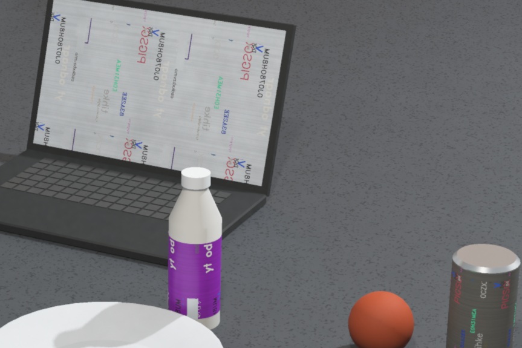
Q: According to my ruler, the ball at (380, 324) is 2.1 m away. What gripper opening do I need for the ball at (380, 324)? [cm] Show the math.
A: Depth = 210.0 cm, as given
Opposite edges: (357, 300), (404, 347)
Size in the image = sqrt((404 - 357)**2 + (347 - 300)**2) = 66 px
Focal length ~ 1870 px
True size = depth * size in the image / focal length = 210.0 * 66 / 1870 = 7.4 cm
